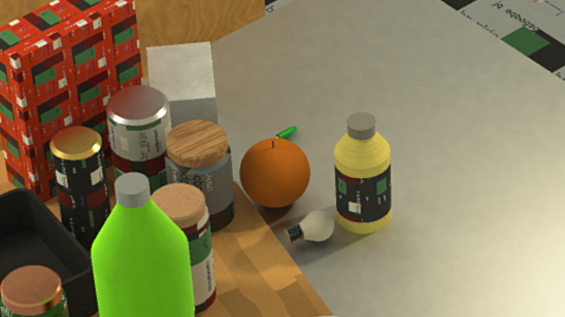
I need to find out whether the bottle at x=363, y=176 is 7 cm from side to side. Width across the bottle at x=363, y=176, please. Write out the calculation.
Depth ≈ 236.1 cm
Endpoints: (335, 173), (390, 172)
Size in the image = sqrt((390 - 335)^2 + (173 - 172)^2) = 55 px
Focal length ≈ 2290 px
Real size = depth * size in the image / focal length = 236.1 * 55 / 2290 = 5.7 cm
